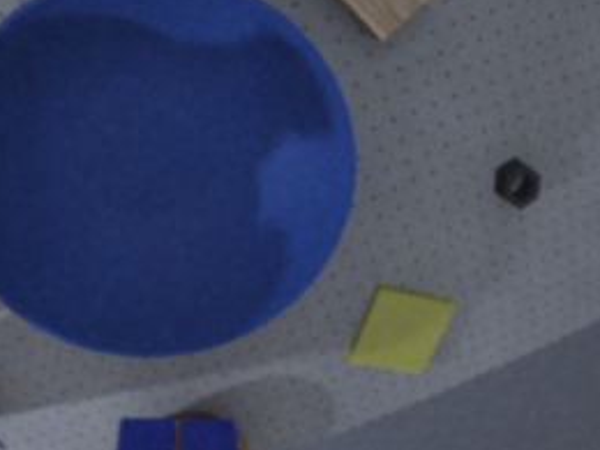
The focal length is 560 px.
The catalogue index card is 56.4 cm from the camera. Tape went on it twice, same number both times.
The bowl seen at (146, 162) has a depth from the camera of 28.7 cm.
